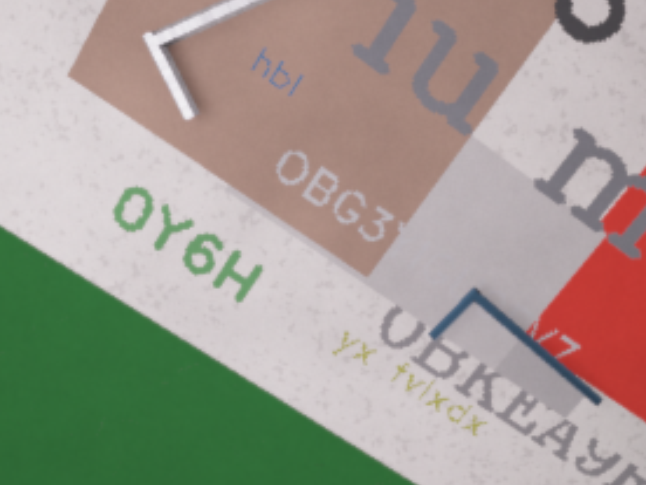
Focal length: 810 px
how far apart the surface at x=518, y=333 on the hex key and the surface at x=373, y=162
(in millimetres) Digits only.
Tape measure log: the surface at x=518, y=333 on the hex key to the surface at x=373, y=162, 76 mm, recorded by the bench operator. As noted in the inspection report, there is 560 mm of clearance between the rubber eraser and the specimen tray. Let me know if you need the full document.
76

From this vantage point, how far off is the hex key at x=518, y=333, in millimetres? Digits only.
271

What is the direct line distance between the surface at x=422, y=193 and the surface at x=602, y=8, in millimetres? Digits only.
79

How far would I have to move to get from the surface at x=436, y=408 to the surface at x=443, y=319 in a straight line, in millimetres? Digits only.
36

